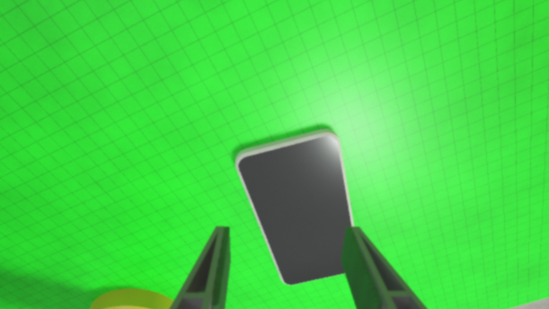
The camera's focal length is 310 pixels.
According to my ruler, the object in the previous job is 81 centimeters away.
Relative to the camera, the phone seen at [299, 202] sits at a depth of 23.8 centimeters.
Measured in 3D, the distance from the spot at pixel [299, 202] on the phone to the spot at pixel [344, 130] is 6.4 centimeters.
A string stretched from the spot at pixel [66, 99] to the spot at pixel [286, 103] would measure 13.5 centimeters.
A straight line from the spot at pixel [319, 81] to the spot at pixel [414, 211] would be 14.7 centimeters long.
